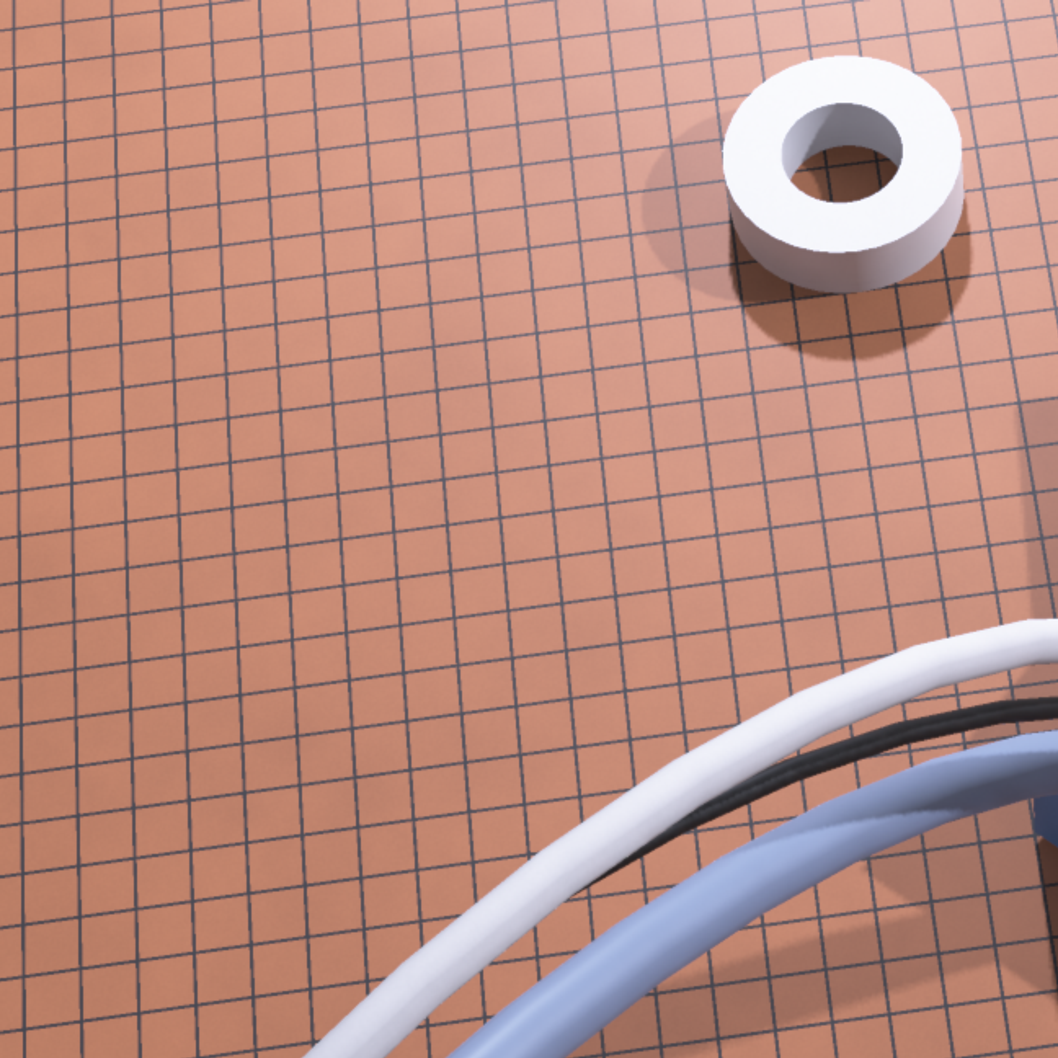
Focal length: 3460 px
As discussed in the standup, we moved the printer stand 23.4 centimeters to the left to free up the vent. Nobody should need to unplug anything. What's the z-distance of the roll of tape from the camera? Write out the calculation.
Real size ≈ 6.1 cm
Endpoints: (726, 183), (961, 165)
Size in pixels = √((961 − 726)² + (183 − 165)²) = 236 px
Distance = focal length × real size / size in pixels = 3460 × 6.1 / 236 = 89.4 cm
